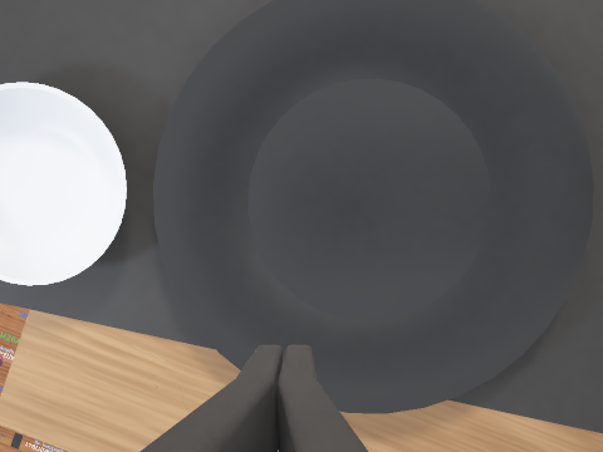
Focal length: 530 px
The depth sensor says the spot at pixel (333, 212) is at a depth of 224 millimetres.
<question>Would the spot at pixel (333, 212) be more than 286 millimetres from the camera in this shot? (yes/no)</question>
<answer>No</answer>
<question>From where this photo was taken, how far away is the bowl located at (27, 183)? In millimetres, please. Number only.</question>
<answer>230</answer>
